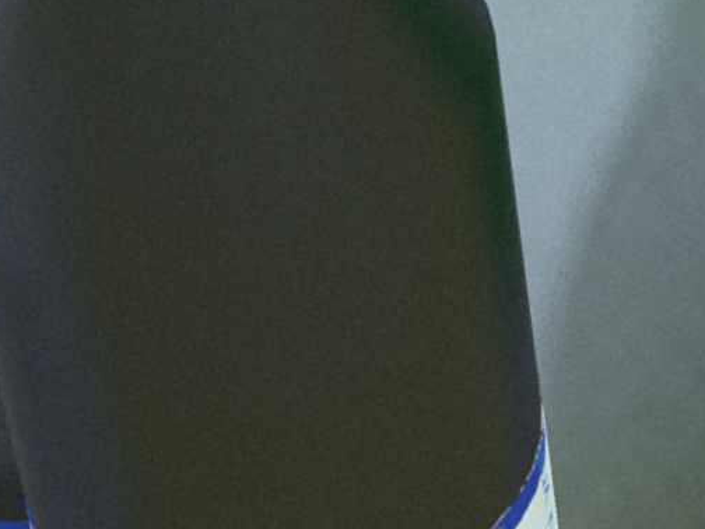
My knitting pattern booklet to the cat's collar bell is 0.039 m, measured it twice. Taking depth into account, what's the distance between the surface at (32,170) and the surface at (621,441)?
0.269 m
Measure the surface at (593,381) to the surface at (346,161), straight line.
0.245 m
